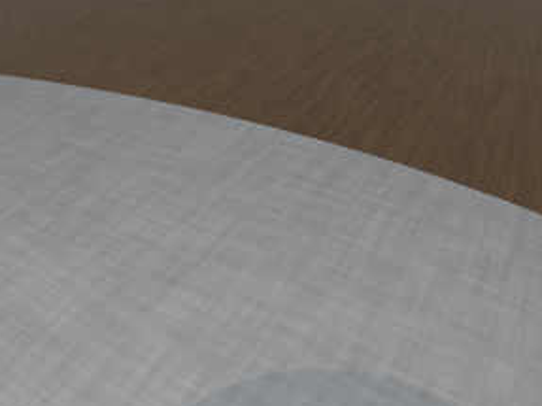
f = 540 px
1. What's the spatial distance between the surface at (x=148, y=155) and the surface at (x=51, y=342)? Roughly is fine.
~19 centimeters.
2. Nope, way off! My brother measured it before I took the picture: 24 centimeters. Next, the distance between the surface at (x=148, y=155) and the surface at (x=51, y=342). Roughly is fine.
24 centimeters.
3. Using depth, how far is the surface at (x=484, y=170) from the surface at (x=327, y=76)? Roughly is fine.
~95 centimeters.
